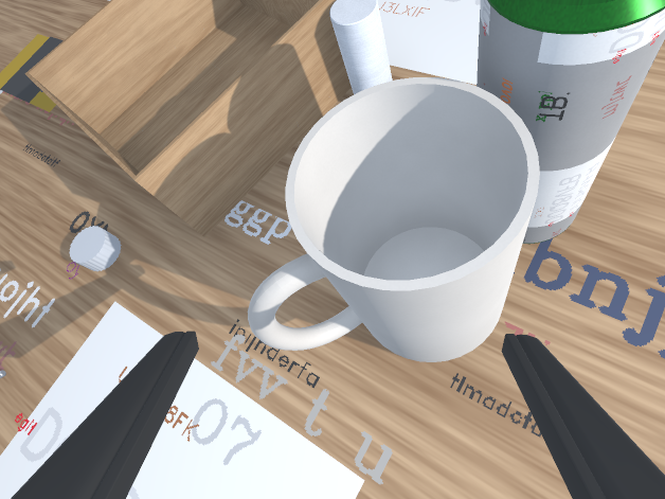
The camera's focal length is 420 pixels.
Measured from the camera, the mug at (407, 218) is 8.7 inches away.
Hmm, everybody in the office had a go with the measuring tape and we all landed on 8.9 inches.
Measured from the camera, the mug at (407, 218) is 8.9 inches away.
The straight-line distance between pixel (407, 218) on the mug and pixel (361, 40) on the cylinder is 4.2 inches.
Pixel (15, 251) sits 12.8 inches from the camera.
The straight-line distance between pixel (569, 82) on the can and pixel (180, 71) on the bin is 12.8 inches.
